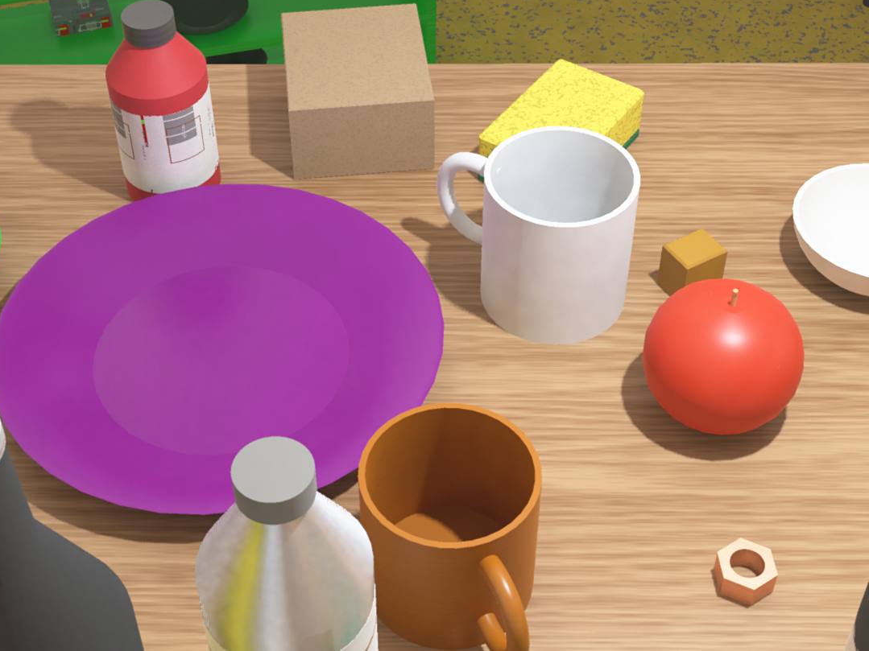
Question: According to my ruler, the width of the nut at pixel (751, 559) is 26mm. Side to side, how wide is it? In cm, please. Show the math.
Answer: Real span = 2.6 cm, as given
No estimate is needed, so the answer is 2.6 cm.
